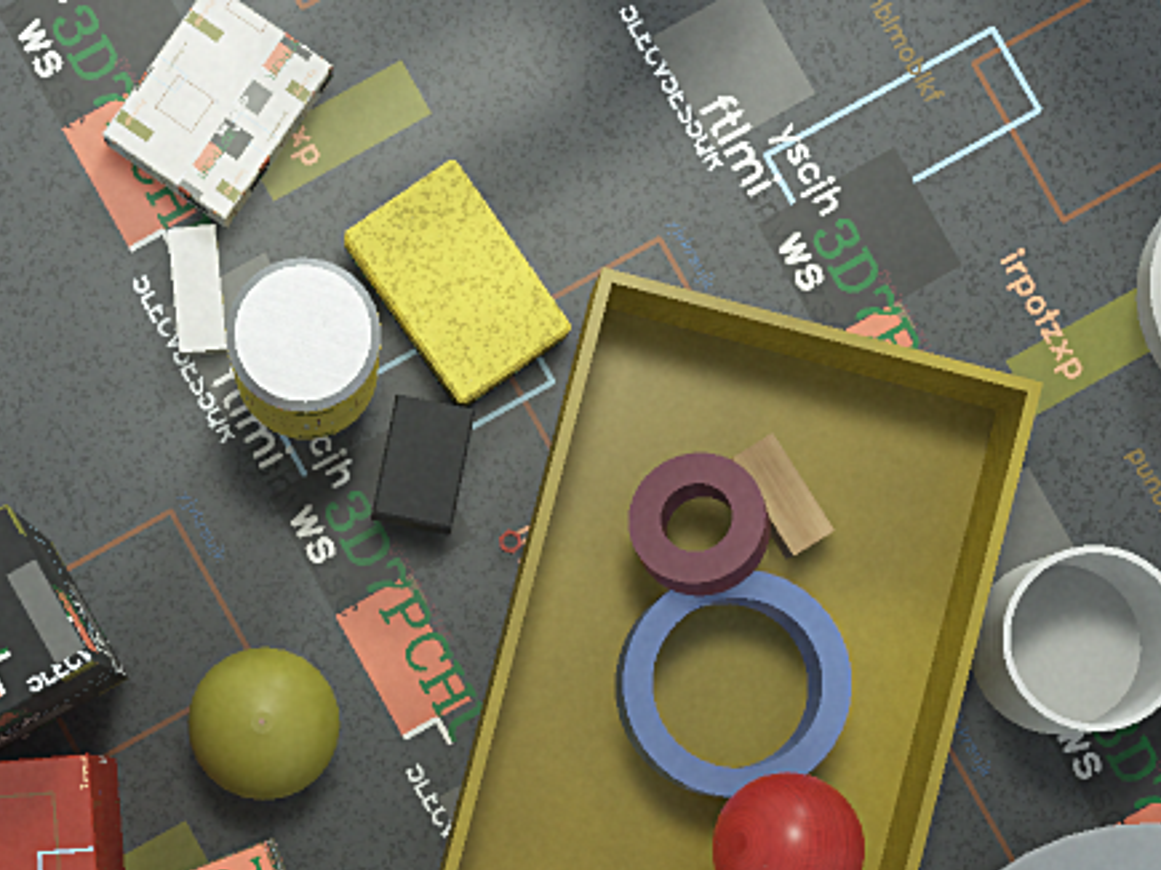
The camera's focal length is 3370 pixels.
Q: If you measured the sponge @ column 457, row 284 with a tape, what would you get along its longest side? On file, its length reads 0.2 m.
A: 0.2 m
